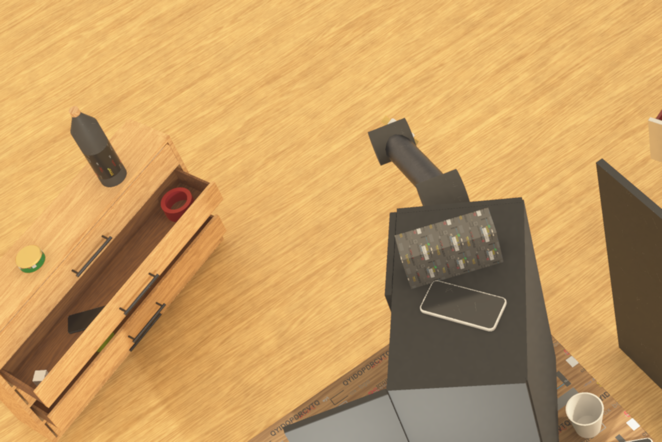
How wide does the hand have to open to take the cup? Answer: 0.08 m or so.
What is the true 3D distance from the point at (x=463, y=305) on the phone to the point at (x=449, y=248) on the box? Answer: Straight line: 0.11 m.
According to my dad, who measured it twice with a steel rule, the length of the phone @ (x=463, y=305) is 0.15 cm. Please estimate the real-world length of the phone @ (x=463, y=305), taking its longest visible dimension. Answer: About 0.15 m, going by the photo. Is 0.15 cm a typo?
